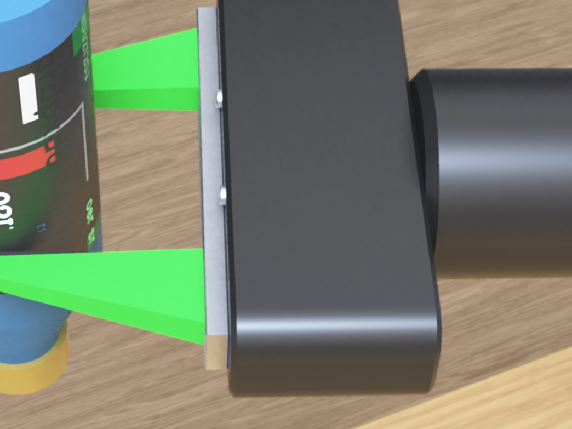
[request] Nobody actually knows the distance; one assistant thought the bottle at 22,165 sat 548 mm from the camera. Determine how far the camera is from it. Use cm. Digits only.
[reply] 40.3
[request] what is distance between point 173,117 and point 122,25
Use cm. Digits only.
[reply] 18.3
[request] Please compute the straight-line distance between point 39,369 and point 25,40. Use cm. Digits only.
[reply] 14.4
